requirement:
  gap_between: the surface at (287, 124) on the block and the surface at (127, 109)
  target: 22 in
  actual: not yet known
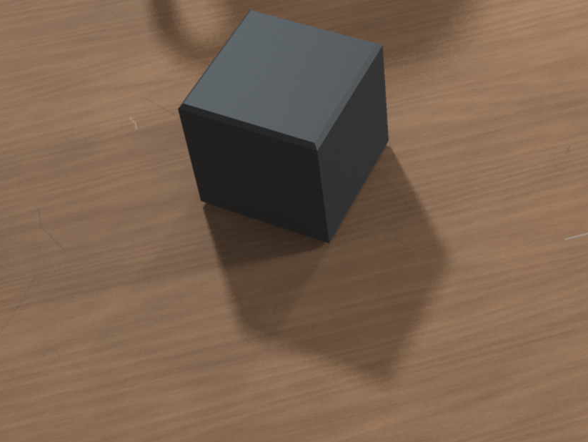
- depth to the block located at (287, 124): 14.8 in
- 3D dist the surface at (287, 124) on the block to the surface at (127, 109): 3.9 in
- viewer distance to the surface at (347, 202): 16.1 in
